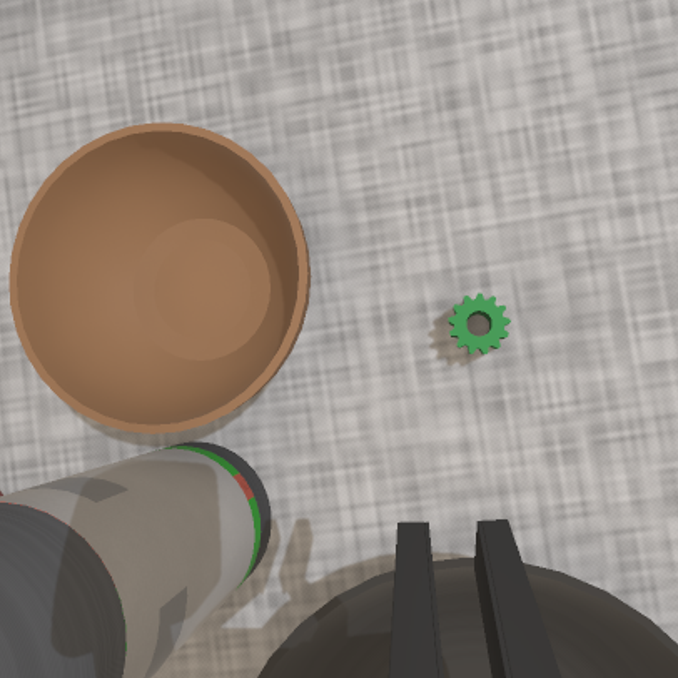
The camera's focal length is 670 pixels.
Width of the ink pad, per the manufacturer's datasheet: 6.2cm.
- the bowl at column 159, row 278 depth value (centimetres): 28.3
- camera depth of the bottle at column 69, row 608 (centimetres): 14.2
